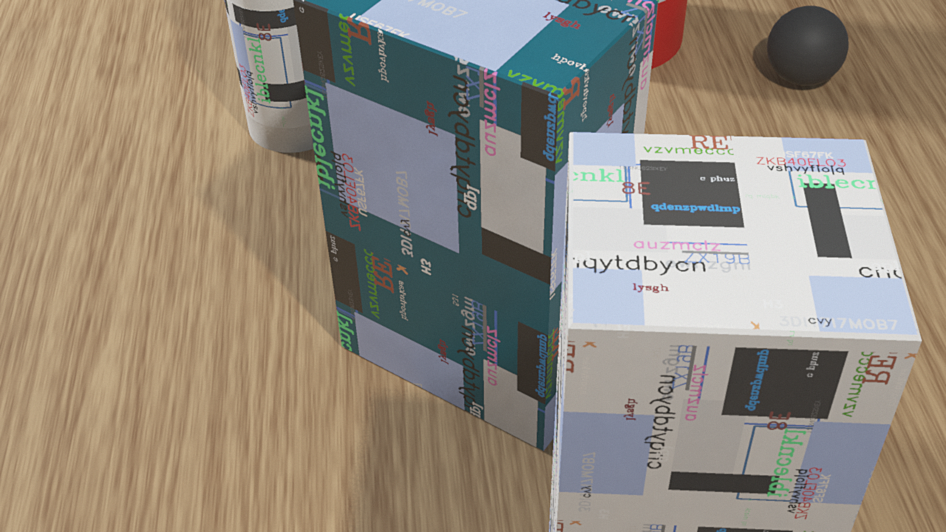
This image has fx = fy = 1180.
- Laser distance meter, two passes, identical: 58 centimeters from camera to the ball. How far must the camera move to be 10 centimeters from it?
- 48 centimeters.
